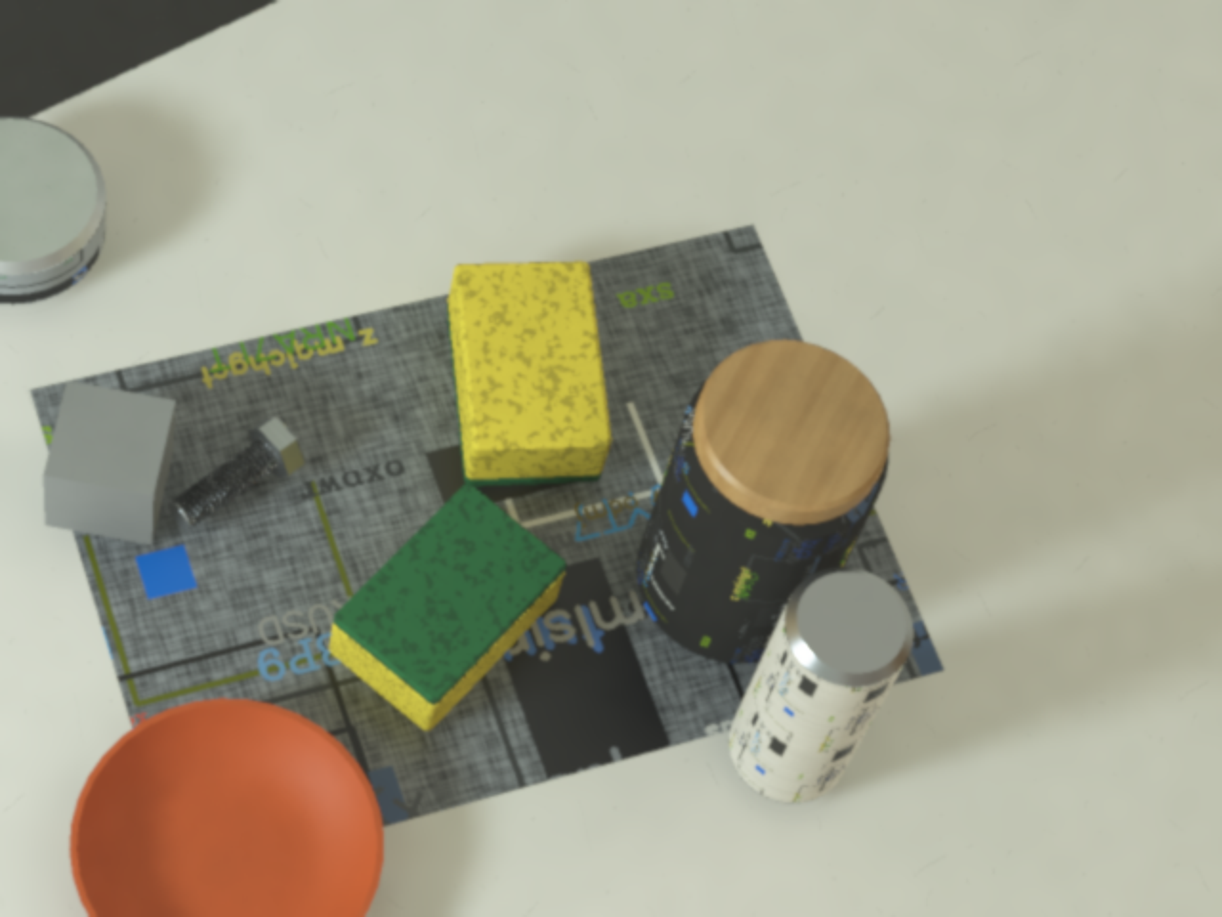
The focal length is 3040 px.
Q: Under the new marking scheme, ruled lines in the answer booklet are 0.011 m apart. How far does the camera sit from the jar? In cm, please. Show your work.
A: Actual size ≈ 8.4 cm
Edge pixels: (669, 464), (857, 539)
Size in the image = √((857 − 669)² + (539 − 464)²) = 202 px
Depth = focal length × actual size / size in the image = 3040 × 8.4 / 202 = 126.4 cm
